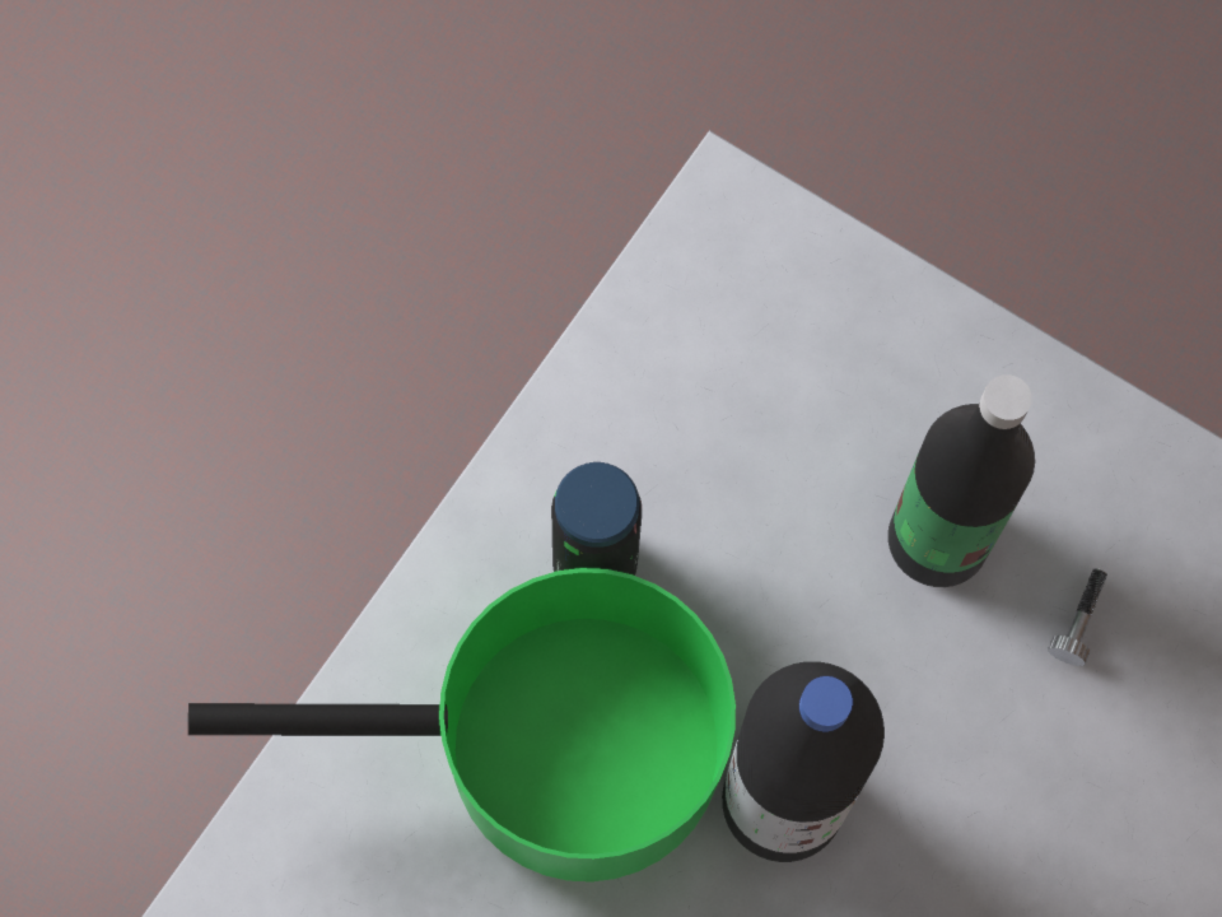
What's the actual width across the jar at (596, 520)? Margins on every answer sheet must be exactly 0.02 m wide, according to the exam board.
0.06 m
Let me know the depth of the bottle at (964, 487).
1.61 m
